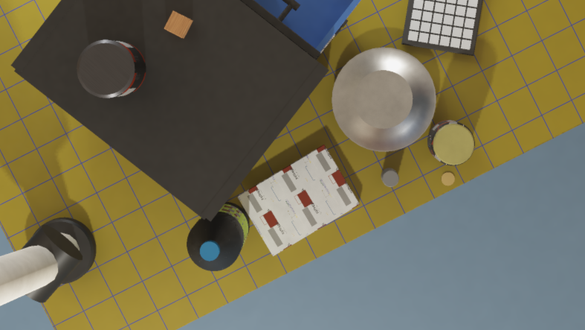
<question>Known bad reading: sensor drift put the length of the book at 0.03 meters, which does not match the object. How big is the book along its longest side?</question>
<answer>0.18 meters</answer>
